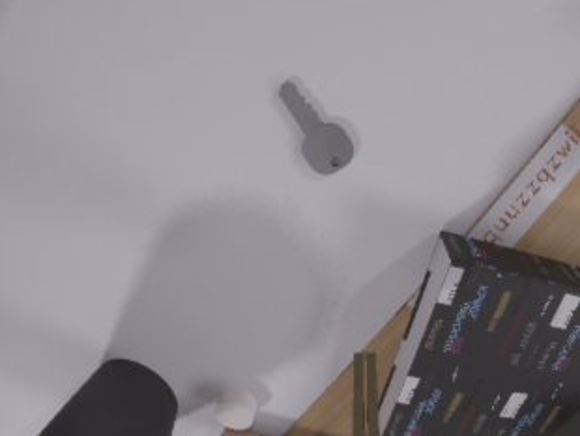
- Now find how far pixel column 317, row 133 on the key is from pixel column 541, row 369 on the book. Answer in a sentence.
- It's about 14.3 centimetres.
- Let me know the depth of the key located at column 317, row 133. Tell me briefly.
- Maybe 17.4 centimetres.
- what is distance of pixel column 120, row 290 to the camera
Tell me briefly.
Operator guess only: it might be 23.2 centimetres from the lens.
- About 22 centimetres.
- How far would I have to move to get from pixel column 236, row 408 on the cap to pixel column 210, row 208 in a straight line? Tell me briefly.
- About 11 centimetres.
